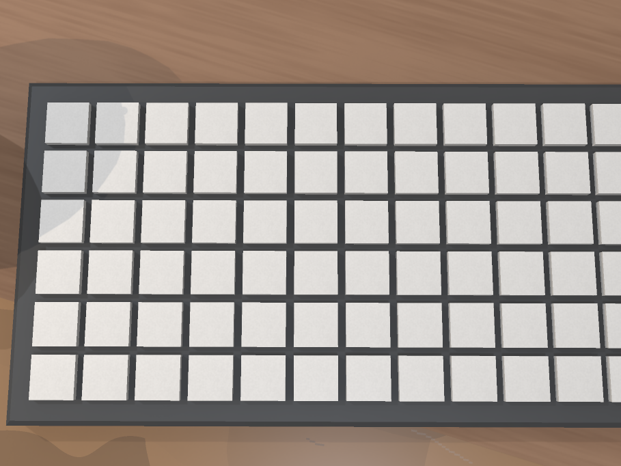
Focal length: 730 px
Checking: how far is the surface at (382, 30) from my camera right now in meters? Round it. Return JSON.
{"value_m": 0.3}
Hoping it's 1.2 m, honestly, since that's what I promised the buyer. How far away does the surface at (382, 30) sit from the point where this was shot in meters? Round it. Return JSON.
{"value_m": 0.3}
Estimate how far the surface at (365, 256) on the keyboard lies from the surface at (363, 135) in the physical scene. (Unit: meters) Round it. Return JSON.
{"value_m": 0.05}
